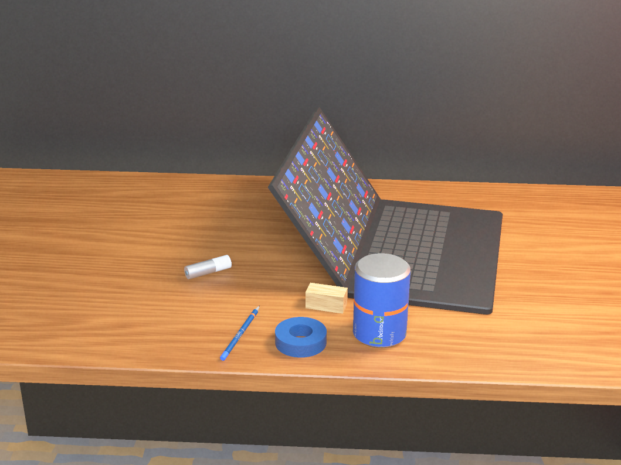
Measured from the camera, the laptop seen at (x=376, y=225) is 1.61 metres away.
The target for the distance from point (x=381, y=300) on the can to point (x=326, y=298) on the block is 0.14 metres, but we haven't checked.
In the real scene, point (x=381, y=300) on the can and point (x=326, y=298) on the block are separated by 0.13 metres, point to point.
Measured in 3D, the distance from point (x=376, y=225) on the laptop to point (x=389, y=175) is 0.29 metres.
